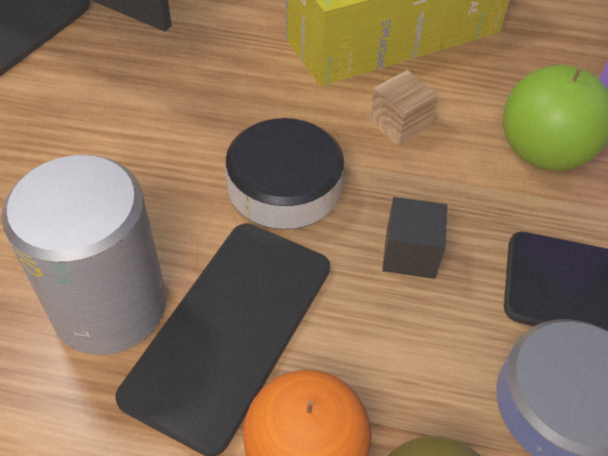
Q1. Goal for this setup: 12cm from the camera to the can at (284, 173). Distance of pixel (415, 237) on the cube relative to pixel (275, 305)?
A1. 10.1cm

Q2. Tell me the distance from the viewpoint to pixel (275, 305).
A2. 45.3cm

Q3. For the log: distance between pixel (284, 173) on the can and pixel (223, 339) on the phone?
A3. 12.4cm

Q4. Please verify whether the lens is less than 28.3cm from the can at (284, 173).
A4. no

